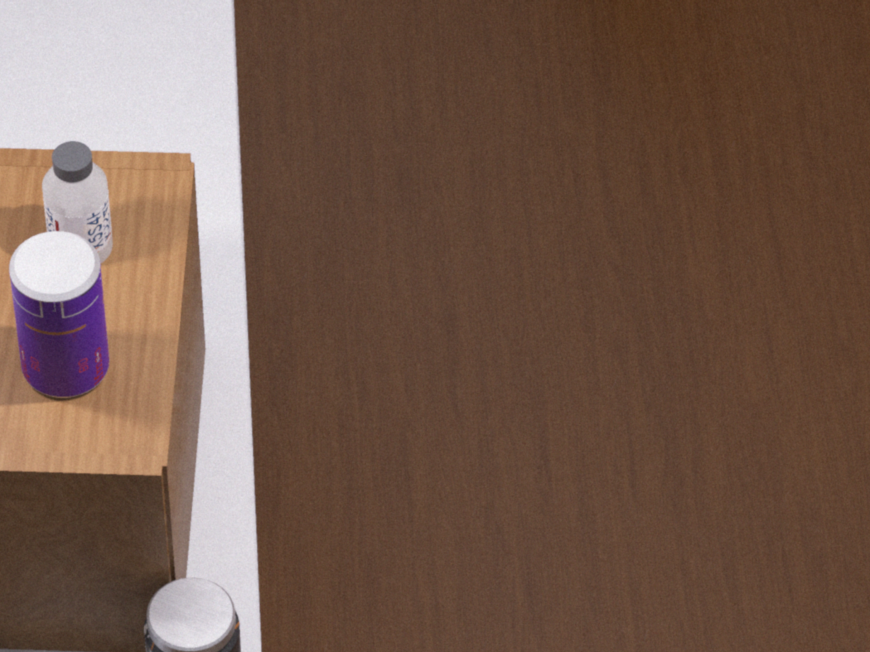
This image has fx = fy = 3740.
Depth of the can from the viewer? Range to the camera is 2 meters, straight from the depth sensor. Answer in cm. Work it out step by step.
Distance ≈ 200.0 cm (given)
So the depth is 200.0 cm.
